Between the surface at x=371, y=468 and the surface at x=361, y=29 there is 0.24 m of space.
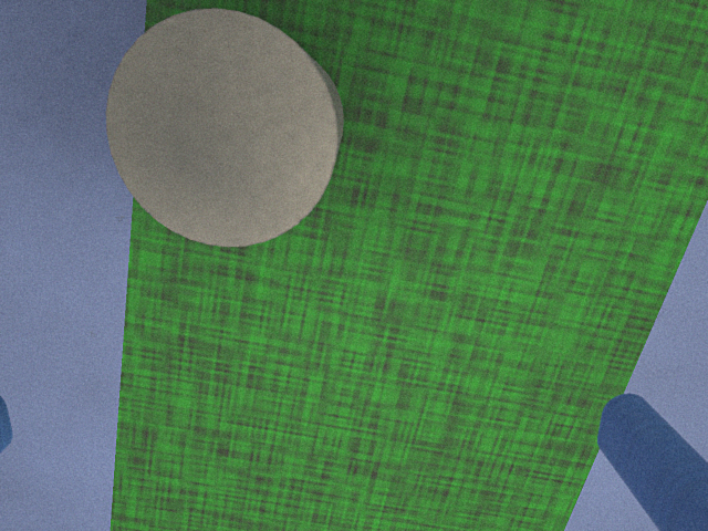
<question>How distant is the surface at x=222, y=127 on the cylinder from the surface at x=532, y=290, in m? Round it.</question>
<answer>0.19</answer>
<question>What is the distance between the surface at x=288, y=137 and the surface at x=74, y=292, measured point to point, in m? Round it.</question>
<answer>0.19</answer>
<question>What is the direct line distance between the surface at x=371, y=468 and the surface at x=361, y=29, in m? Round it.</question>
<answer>0.24</answer>
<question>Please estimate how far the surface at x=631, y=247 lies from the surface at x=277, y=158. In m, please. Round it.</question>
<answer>0.2</answer>
